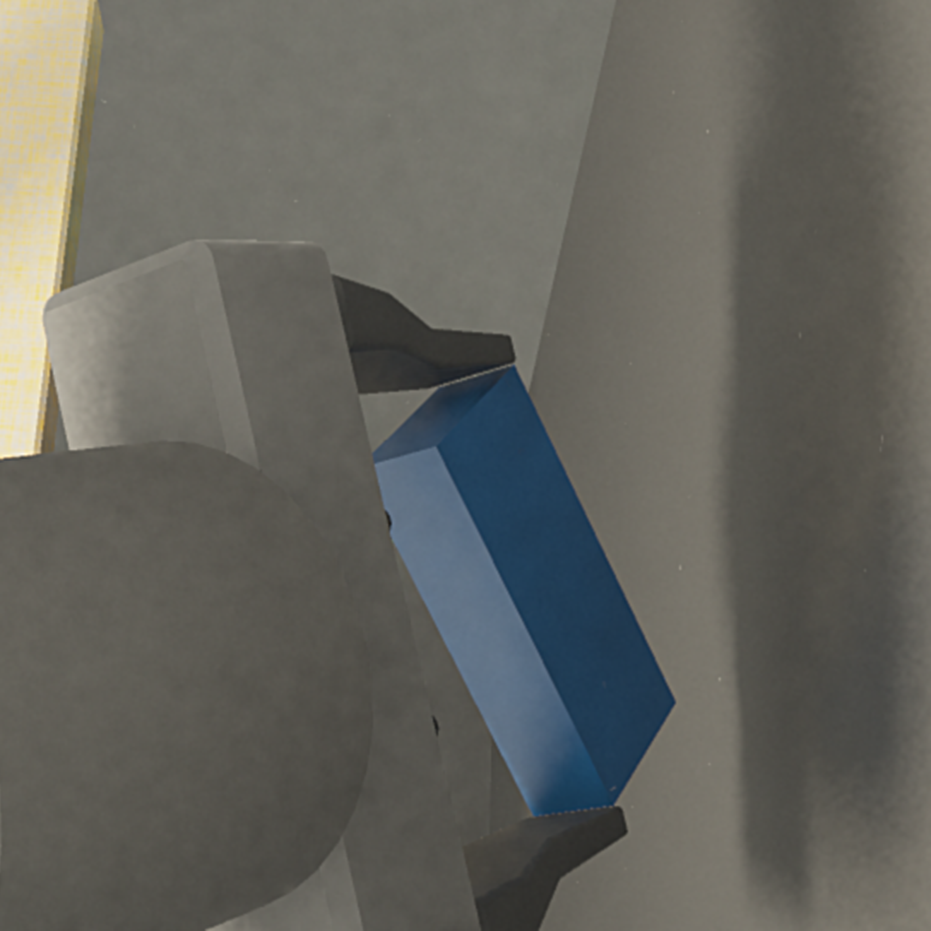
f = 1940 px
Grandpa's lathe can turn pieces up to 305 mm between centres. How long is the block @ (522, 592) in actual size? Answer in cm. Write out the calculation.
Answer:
Depth ≈ 36.8 cm
Endpoints: (428, 398), (619, 796)
Apparent span = √((619 − 428)² + (796 − 398)²) = 441 px
True span = depth × apparent span / focal length = 36.8 × 441 / 1940 = 8.4 cm
